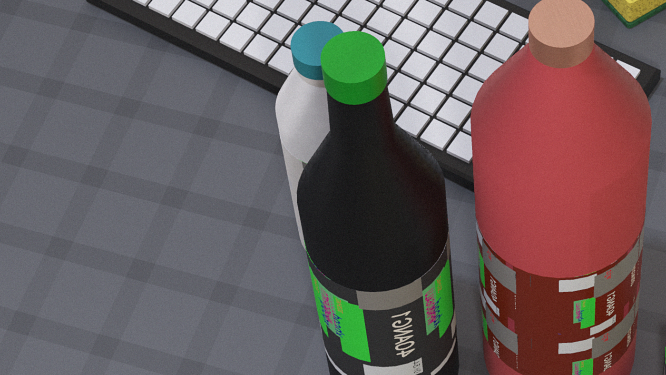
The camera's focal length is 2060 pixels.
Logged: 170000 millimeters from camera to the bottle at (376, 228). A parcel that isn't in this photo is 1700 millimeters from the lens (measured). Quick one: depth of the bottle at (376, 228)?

It looks closer to 1016 millimeters, so I'd double-check that 170000 millimeters.

